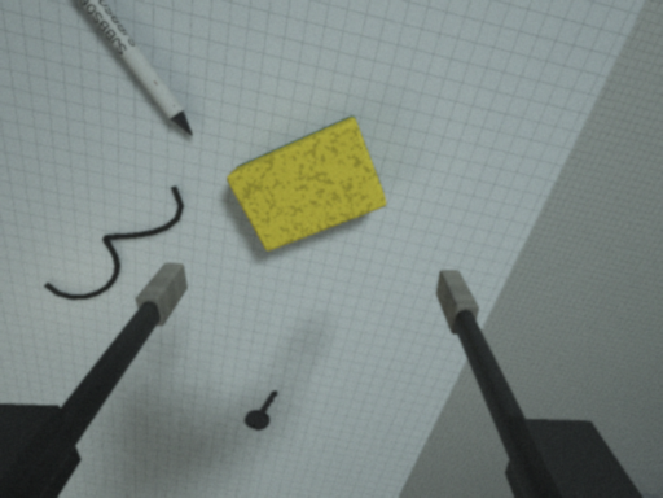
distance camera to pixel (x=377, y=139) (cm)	26
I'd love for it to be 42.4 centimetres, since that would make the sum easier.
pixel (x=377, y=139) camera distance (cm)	26
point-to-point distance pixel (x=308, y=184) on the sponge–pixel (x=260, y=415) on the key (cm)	24.5
